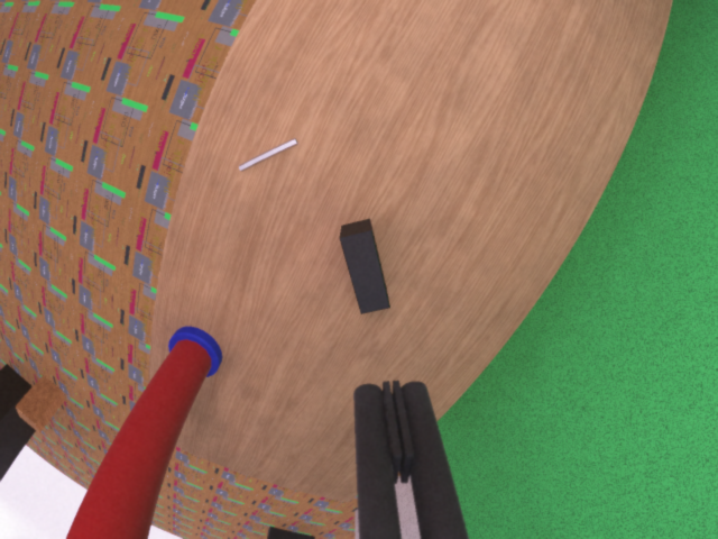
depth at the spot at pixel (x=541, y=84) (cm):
30.2
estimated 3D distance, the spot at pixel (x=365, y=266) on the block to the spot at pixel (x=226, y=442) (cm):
50.8
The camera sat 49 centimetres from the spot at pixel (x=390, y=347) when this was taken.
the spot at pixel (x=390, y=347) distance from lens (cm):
49
